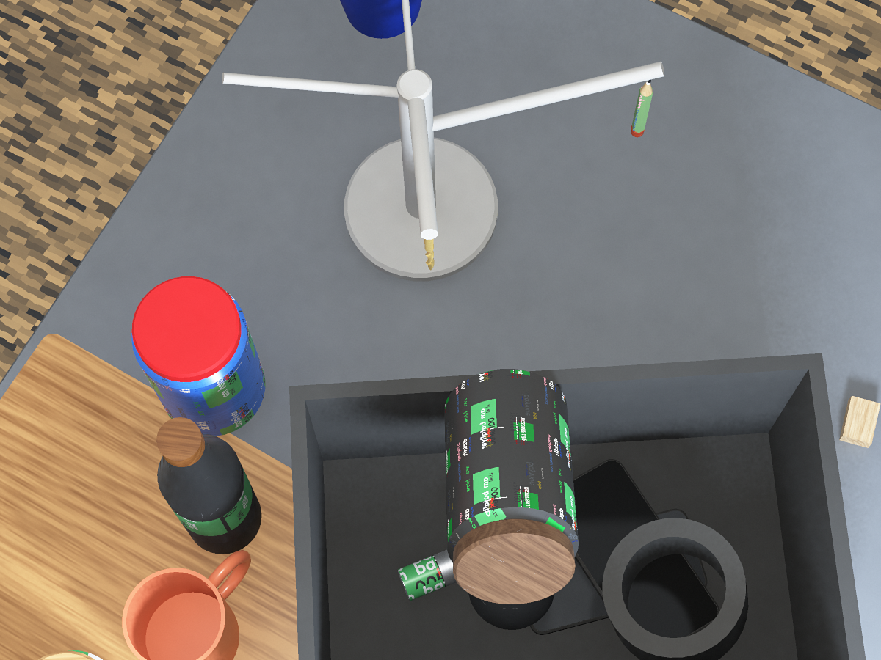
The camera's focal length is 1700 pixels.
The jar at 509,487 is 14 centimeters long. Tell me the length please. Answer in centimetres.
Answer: 14 centimeters
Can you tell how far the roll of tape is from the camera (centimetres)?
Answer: 111.3 centimeters
